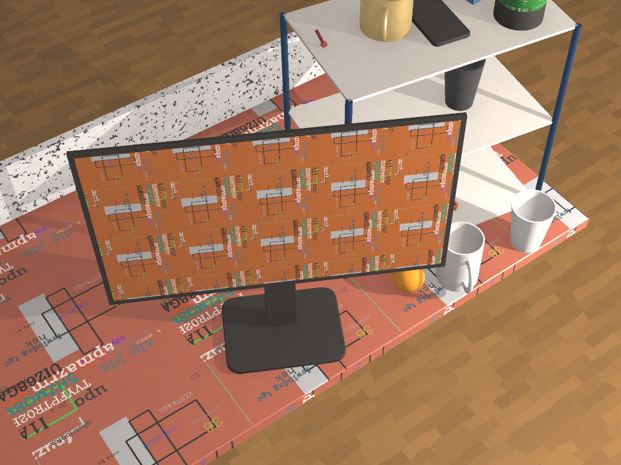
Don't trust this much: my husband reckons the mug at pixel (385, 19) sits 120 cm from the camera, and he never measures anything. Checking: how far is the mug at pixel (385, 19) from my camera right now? 160 cm
